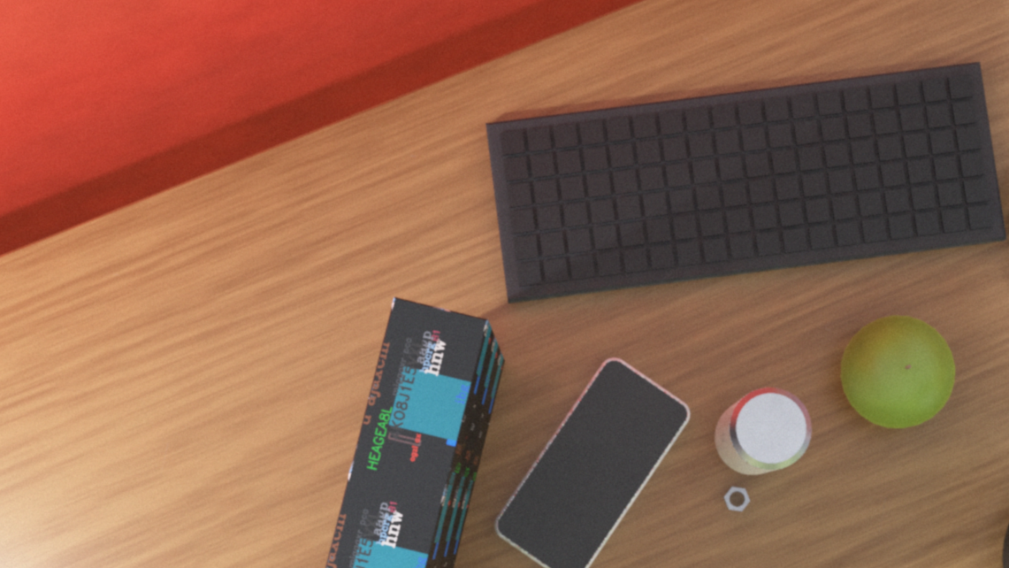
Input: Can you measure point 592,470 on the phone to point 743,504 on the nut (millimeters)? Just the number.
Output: 109
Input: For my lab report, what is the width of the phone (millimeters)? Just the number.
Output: 72
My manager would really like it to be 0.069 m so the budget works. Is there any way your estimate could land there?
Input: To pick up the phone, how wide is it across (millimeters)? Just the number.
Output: 72
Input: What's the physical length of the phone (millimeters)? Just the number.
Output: 152
